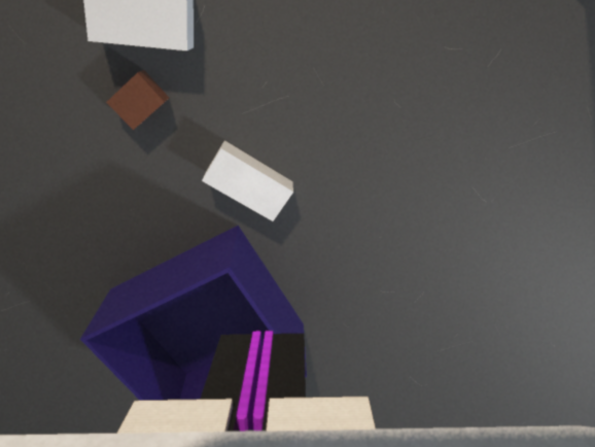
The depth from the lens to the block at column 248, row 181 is 13 inches.
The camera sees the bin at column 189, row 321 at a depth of 16 inches.
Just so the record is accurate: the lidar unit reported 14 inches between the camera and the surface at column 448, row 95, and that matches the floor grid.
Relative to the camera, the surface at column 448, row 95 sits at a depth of 14 inches.
